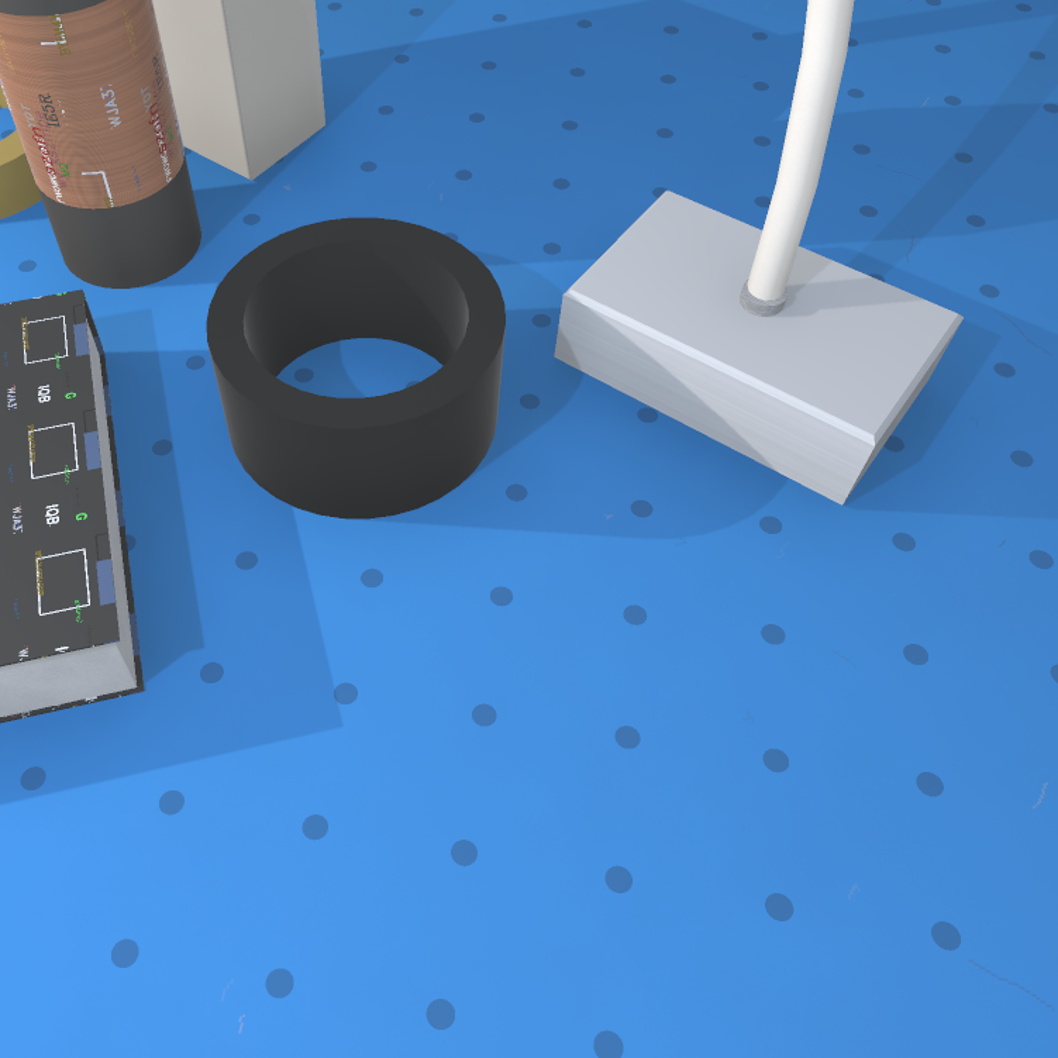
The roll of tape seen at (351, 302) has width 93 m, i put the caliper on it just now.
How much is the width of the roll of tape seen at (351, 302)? Roughly 93 mm. The 93 m figure must have the wrong number or unit.
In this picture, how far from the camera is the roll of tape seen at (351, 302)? 400 mm
